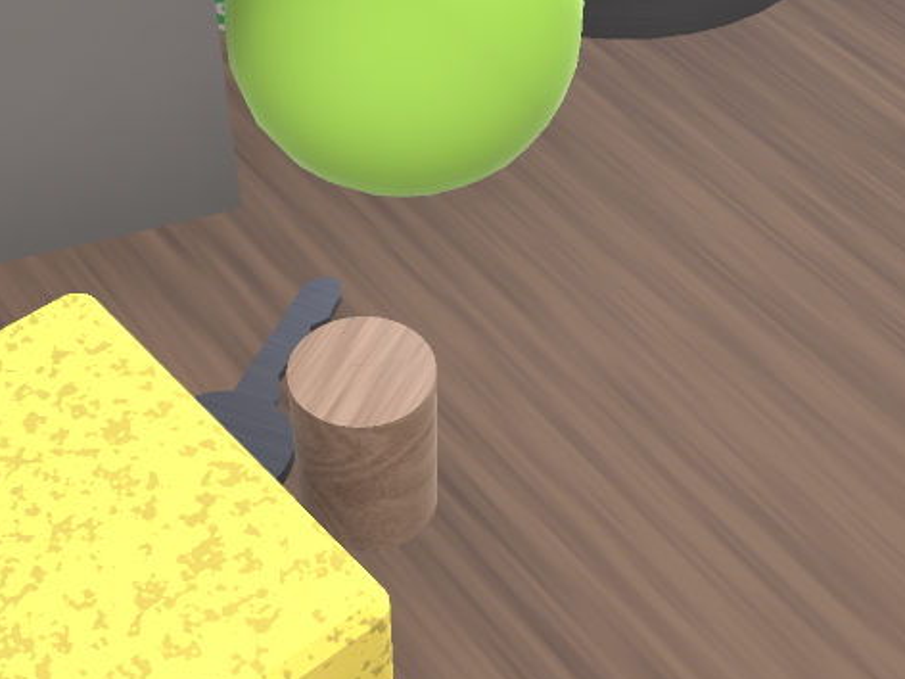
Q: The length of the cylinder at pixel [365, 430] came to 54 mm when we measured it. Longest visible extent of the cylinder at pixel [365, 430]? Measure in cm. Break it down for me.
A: Actual size = 5.4 cm (your figure)
No estimate is needed, so the answer is 5.4 cm.
